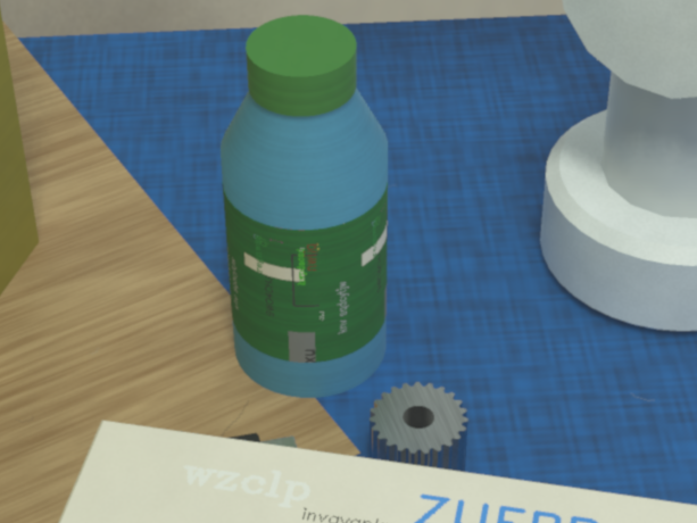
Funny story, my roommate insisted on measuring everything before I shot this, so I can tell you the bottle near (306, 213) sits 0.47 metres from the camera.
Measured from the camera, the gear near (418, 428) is 0.49 metres away.
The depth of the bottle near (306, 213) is 0.47 metres.
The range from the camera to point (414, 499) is 0.411 metres.
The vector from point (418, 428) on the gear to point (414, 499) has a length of 0.08 metres.
